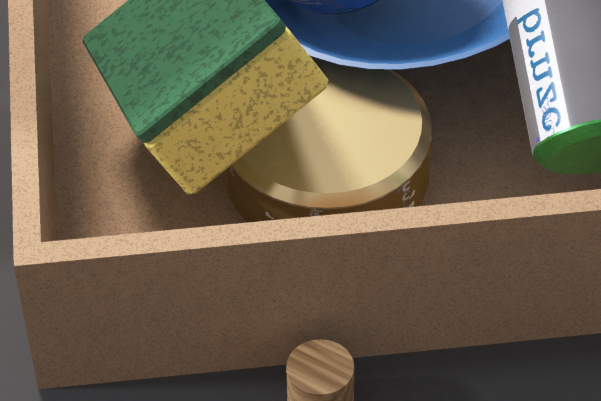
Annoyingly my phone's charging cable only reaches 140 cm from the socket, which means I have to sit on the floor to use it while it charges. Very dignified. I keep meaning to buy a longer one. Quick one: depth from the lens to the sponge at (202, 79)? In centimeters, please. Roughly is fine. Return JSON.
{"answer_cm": 71}
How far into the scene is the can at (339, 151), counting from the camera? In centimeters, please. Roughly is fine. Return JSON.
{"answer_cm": 76}
